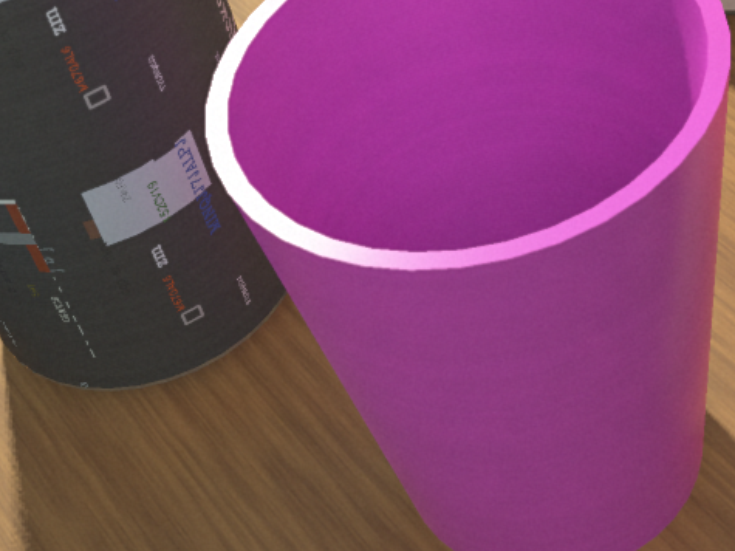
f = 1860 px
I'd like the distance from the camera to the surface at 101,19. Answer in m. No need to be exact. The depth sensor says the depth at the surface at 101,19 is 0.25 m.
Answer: 0.25
